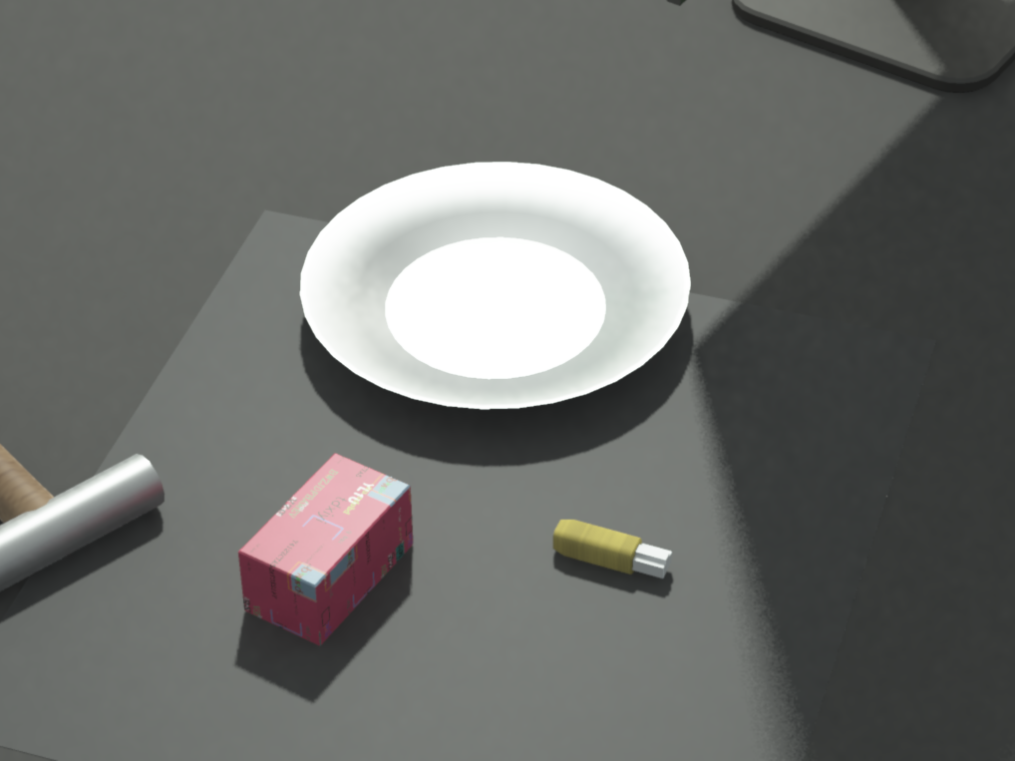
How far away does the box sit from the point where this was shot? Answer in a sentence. I'd estimate 118.7 cm.
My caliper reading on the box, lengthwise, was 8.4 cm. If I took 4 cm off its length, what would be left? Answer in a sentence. That comes to 4.4 cm.
